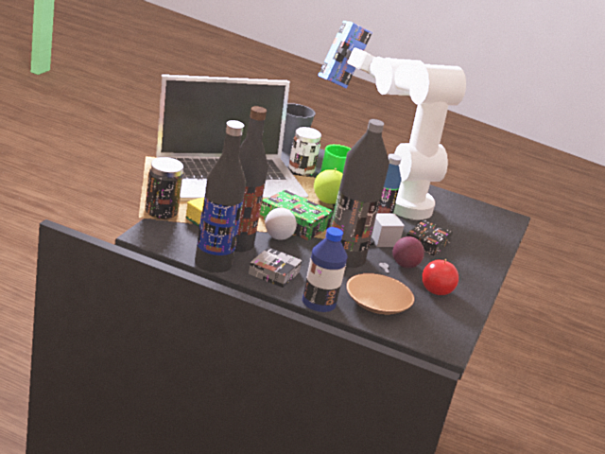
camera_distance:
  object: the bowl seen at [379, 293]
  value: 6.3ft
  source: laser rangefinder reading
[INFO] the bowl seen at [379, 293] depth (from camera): 6.3ft.
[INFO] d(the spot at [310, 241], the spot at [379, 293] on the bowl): 0.7ft.
